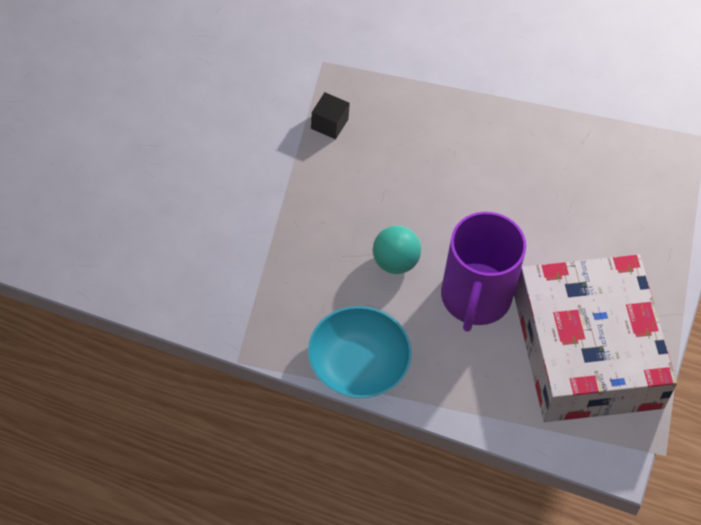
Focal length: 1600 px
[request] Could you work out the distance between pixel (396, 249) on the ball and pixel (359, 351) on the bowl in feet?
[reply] 0.4 feet
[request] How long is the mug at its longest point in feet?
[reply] 0.4 feet
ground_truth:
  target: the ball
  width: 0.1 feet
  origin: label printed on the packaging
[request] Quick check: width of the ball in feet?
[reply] 0.1 feet
